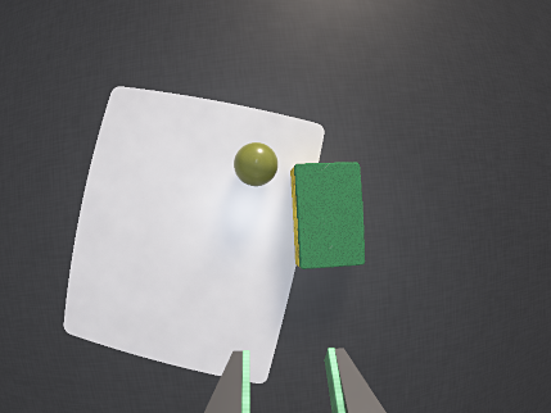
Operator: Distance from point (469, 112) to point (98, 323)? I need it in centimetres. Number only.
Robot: 47.2
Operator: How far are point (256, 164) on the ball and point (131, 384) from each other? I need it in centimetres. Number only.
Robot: 25.7
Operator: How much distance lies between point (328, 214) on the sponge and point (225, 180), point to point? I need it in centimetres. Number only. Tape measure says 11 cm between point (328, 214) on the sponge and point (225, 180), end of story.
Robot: 11
